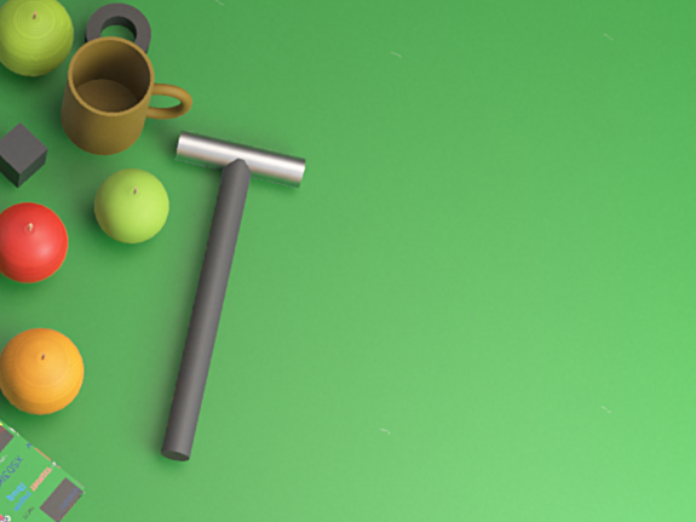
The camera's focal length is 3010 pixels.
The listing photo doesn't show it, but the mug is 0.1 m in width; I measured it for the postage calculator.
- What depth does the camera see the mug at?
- 2.75 m
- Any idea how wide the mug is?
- 0.1 m
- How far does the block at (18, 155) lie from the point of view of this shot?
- 2.69 m
